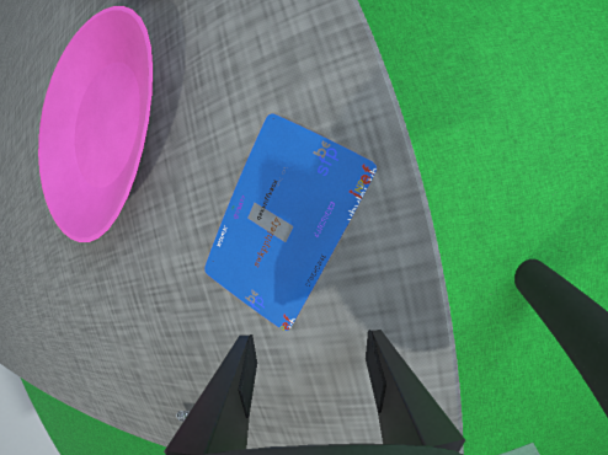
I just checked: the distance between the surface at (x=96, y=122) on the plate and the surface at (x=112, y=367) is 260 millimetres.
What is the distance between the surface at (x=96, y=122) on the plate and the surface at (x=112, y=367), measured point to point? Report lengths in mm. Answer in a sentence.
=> A string stretched from the surface at (x=96, y=122) on the plate to the surface at (x=112, y=367) would measure 260 millimetres.
